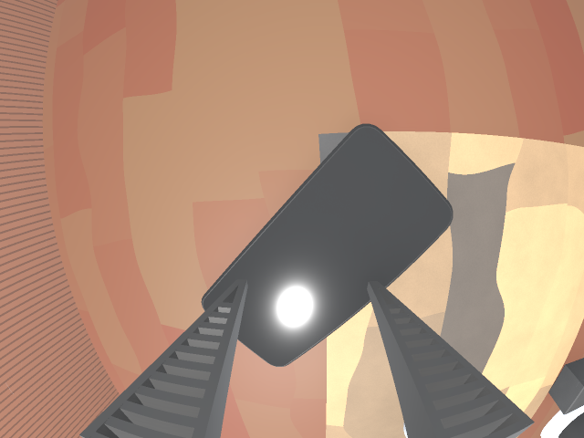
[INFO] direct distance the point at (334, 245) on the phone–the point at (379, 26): 11.9 centimeters
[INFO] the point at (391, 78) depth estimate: 11.6 centimeters
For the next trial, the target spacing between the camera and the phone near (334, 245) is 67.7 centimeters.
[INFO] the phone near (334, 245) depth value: 13.1 centimeters
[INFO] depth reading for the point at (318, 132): 12.9 centimeters
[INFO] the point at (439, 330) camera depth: 14 centimeters
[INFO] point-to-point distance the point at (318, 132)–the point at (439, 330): 13.9 centimeters
